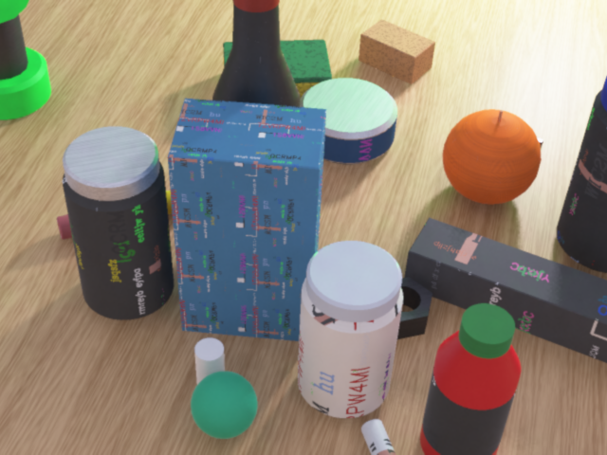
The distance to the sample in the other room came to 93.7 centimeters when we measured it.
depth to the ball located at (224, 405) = 60.1 centimeters.
